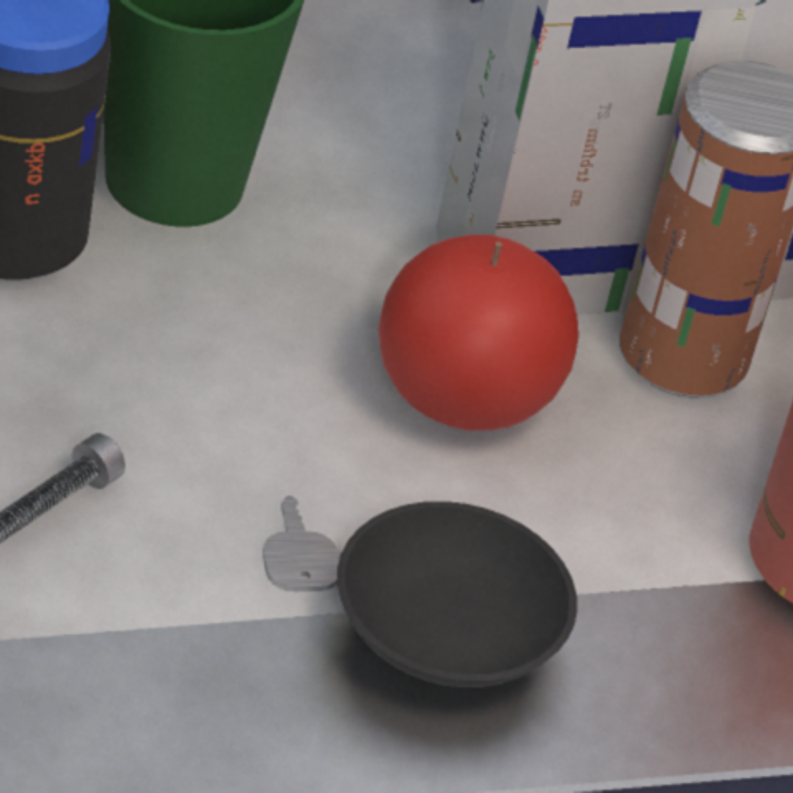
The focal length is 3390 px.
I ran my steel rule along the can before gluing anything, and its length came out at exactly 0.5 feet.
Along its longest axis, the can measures 0.5 feet.
